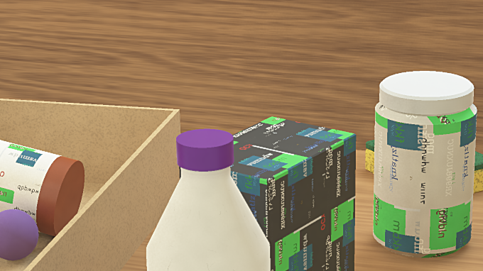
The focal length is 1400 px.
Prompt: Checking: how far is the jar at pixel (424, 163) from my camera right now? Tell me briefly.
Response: Roughly 1.045 m.

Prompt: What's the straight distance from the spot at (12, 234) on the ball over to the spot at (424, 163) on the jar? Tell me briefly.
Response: About 0.315 m, straight-line.

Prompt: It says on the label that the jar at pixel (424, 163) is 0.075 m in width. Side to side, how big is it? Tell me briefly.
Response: 0.075 m wide.

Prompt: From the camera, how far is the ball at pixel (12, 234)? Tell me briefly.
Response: 1.059 m.

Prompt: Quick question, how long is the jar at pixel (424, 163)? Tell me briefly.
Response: 0.143 m.

